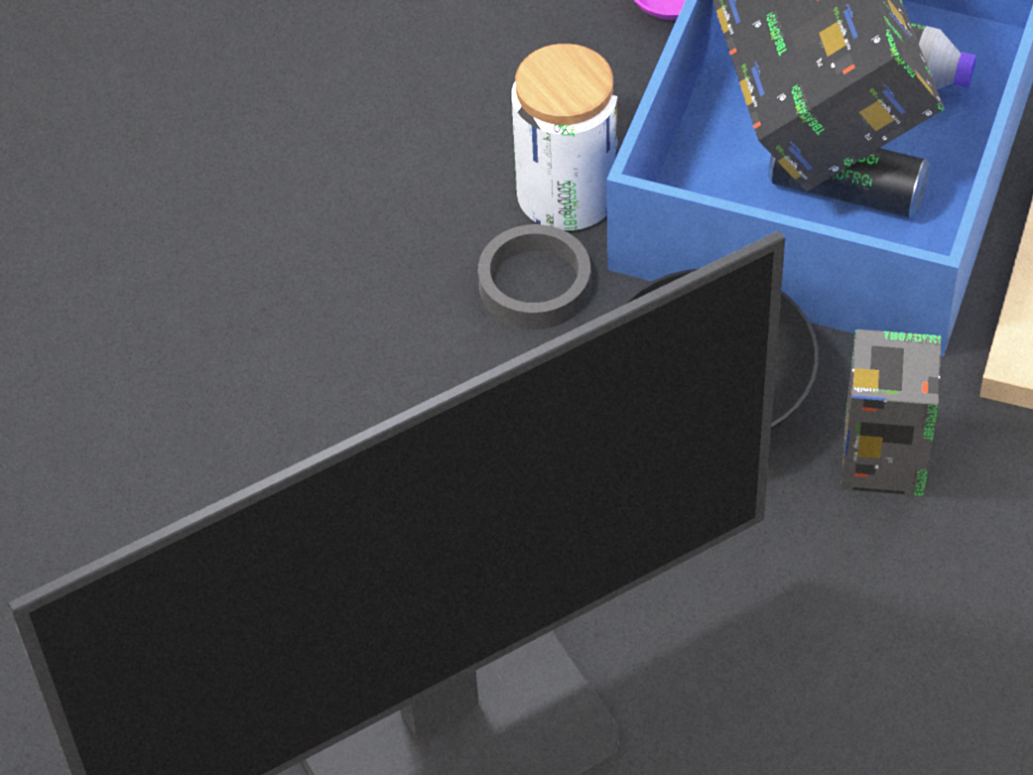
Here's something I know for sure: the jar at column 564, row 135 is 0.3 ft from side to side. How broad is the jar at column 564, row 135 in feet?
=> 0.3
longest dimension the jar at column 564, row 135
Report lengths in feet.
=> 0.6
